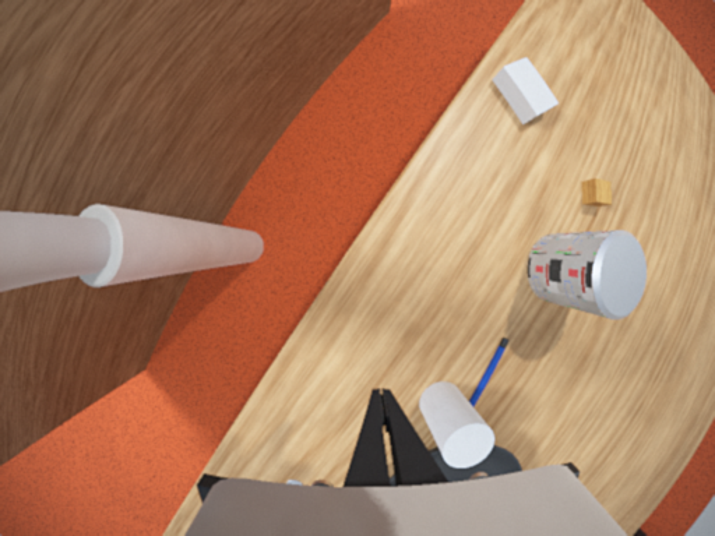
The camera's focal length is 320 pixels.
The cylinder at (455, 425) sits 22.7 cm from the camera.
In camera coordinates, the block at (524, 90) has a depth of 26.4 cm.
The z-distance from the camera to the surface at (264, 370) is 90.9 cm.
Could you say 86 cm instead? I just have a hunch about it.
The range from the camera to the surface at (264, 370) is 90.9 cm.
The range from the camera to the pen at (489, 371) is 30.3 cm.
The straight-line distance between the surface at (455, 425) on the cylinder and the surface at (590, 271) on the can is 16 cm.
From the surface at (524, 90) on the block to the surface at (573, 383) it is 34.2 cm.
